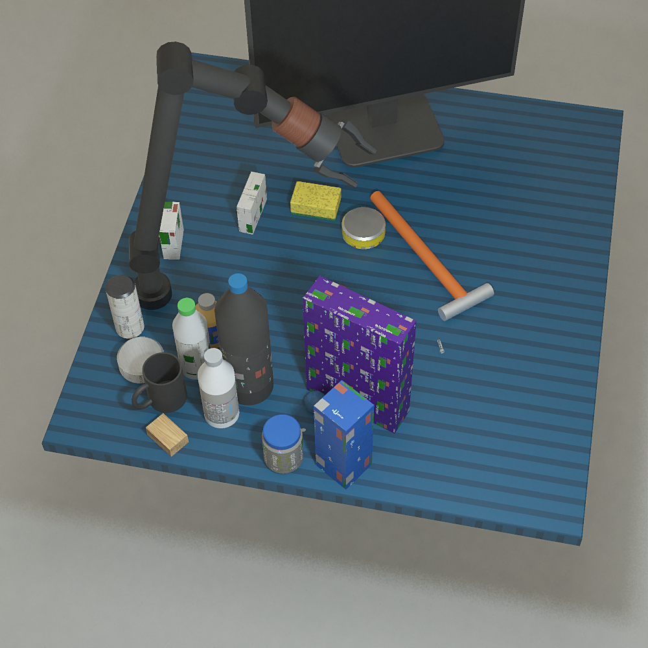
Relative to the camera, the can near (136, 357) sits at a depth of 7.5 ft.
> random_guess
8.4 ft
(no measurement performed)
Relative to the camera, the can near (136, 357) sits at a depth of 7.5 ft.
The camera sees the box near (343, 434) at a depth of 6.7 ft.
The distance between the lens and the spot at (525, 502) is 7.1 ft.
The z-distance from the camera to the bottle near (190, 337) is 7.2 ft.
